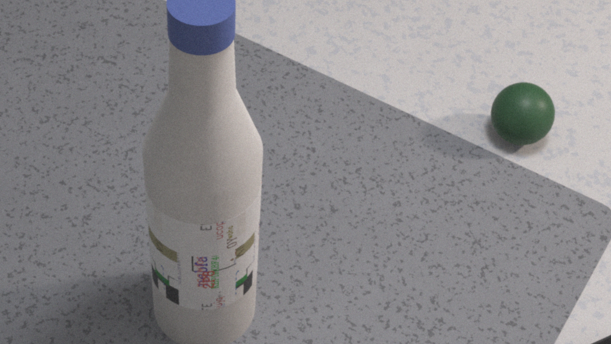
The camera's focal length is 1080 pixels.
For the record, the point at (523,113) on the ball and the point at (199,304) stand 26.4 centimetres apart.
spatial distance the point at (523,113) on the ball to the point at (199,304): 26.4 centimetres
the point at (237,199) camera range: 53 centimetres
